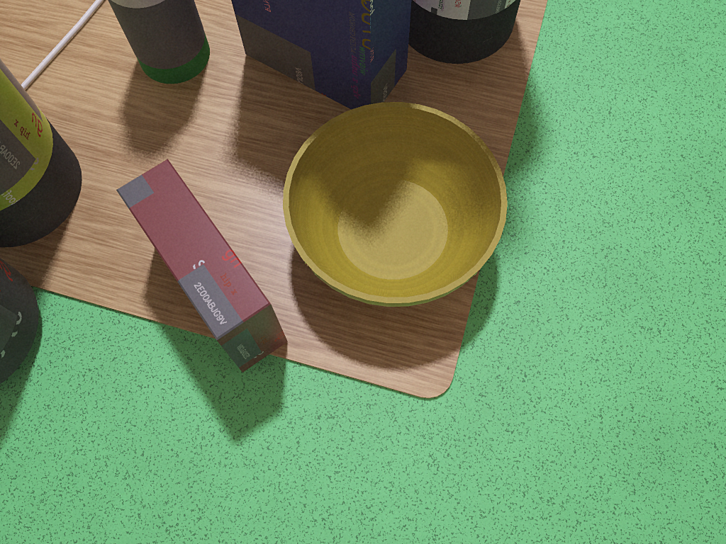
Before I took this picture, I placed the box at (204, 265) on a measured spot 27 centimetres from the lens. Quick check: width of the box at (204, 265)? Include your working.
Distance from the camera ≈ 27.0 cm (as stated)
Opposite edges: (178, 281), (230, 247)
Size in pixels = sqrt((230 - 178)^2 + (281 - 247)^2) = 62 px
Focal length ≈ 700 px
Physical size = distance from the camera * size in pixels / focal length = 27.0 * 62 / 700 = 2.4 cm
